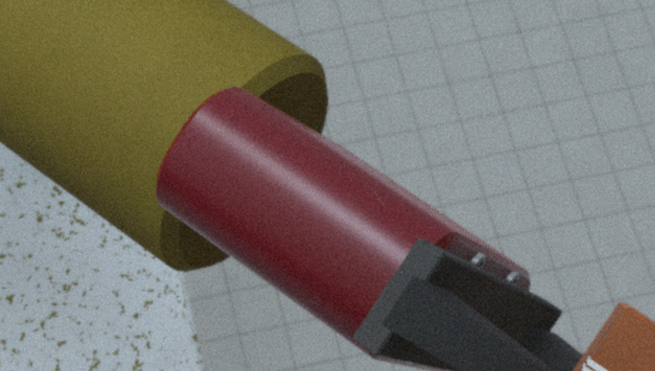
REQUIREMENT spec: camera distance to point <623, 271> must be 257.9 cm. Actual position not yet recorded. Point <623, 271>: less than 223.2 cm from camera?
yes

